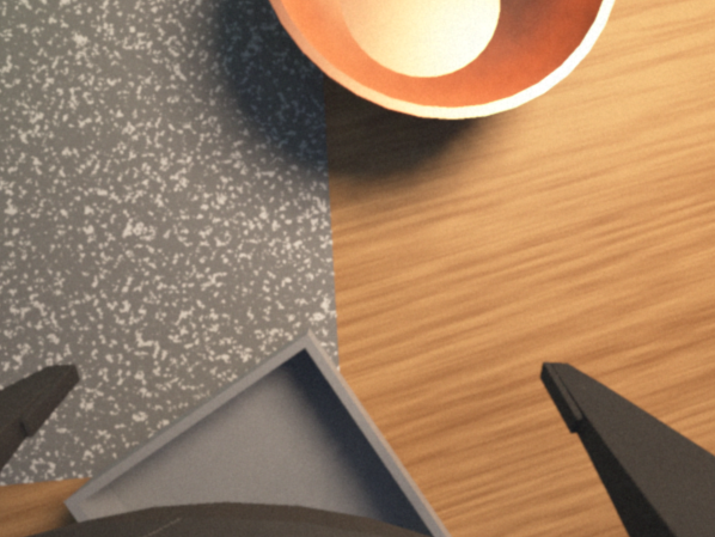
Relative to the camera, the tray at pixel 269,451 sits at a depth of 160 millimeters.
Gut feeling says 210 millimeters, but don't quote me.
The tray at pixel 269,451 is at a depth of 160 millimeters.
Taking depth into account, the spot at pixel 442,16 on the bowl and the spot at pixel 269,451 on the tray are 167 millimeters apart.
